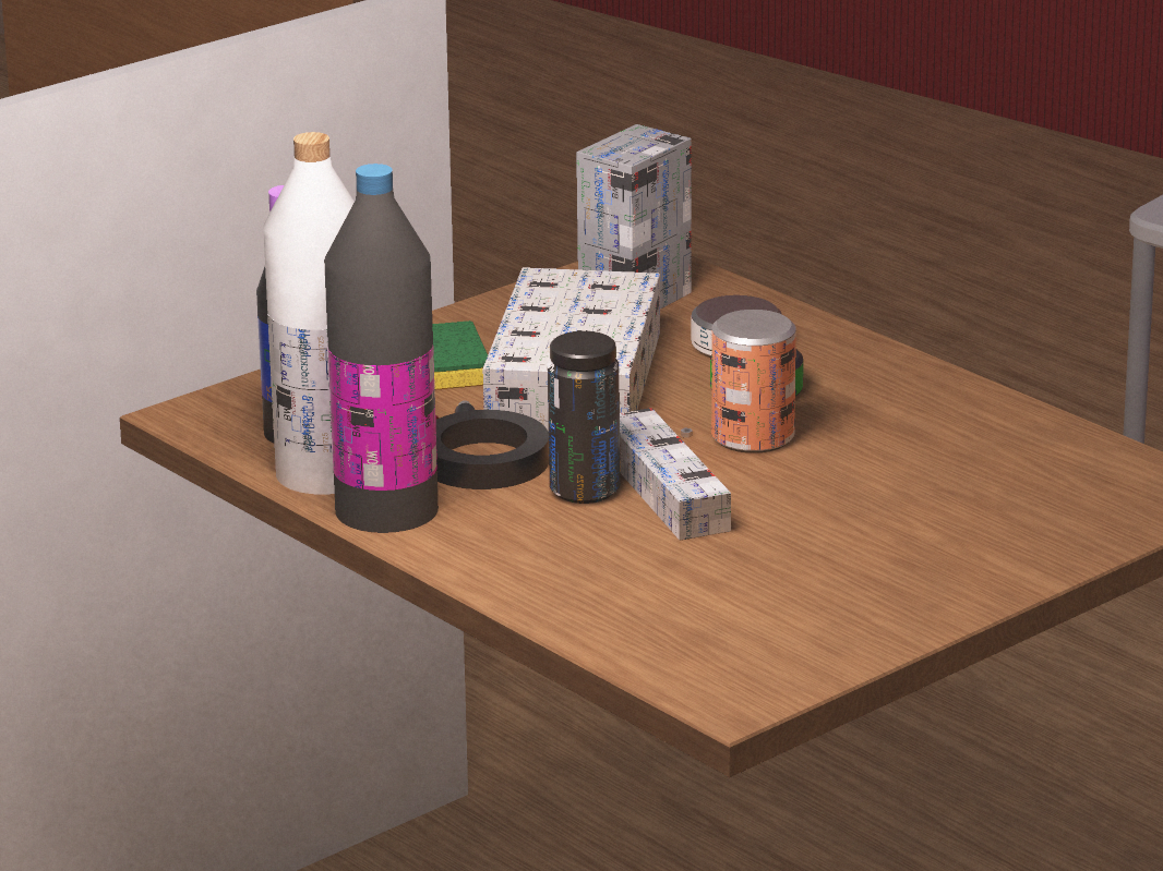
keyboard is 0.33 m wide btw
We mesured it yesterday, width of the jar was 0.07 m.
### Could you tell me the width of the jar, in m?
Measured across, the jar comes to 0.07 m.

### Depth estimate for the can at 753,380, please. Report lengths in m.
The can at 753,380 sits 3.81 m from the camera.

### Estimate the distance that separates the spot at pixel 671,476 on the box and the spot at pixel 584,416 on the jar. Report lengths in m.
The Euclidean distance from the spot at pixel 671,476 on the box to the spot at pixel 584,416 on the jar measures 0.1 m.

